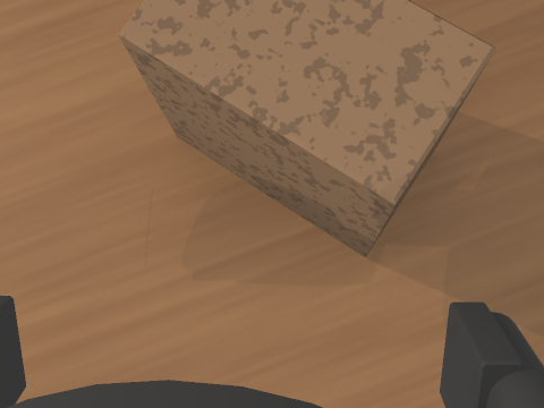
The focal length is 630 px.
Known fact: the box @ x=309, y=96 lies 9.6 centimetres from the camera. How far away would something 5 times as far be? 48 centimetres
